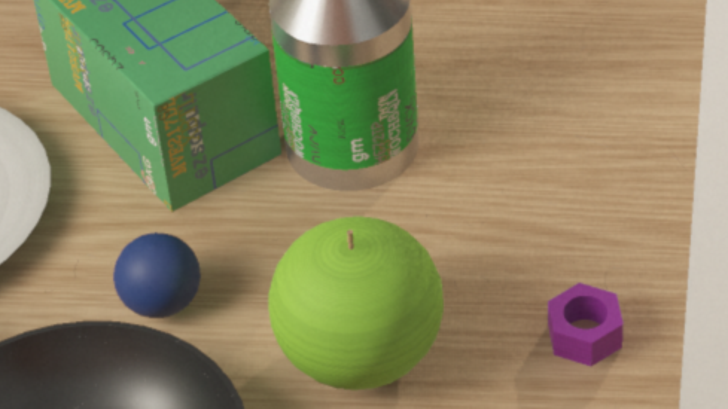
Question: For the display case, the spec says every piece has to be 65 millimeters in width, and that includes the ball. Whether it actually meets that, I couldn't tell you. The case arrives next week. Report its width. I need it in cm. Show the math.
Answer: Distance from the camera: about 94.2 cm
Opposite edges: (113, 275), (200, 275)
Apparent size = 200 - 113 = 87 px
Focal length: about 2050 px
Physical size = distance from the camera * apparent size / focal length = 94.2 * 87 / 2050 = 4.0 cm
